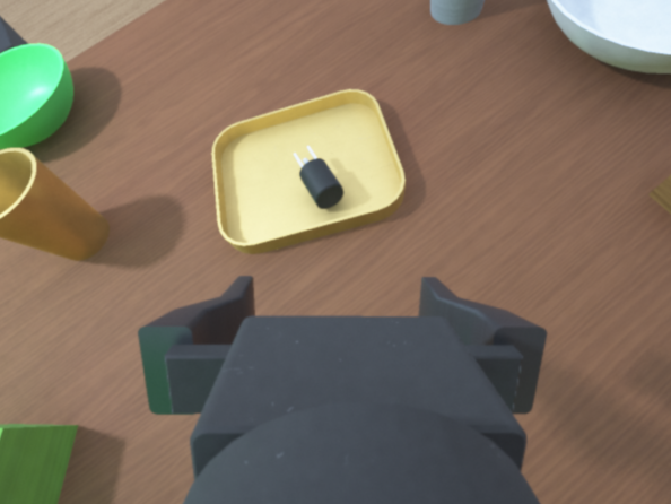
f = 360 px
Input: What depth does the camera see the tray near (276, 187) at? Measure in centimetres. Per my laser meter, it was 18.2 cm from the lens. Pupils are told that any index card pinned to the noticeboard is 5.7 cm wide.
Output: 18.2 cm
